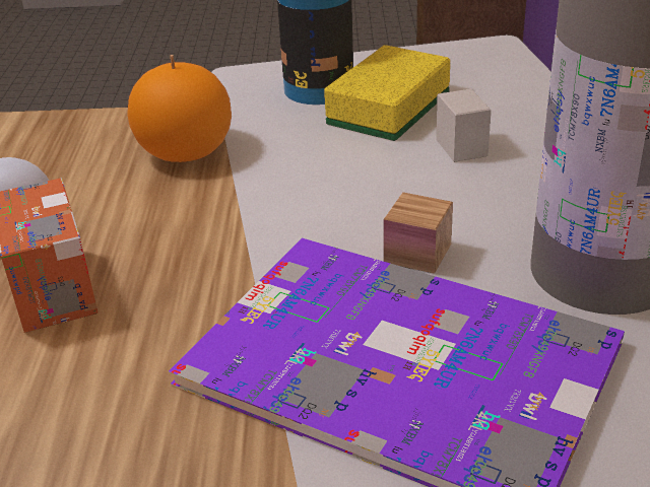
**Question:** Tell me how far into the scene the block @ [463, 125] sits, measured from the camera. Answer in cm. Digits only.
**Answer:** 66.2

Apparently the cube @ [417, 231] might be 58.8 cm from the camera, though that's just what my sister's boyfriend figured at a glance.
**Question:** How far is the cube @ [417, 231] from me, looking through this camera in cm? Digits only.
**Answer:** 55.1

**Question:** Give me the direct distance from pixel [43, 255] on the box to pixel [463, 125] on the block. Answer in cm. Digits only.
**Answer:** 31.6

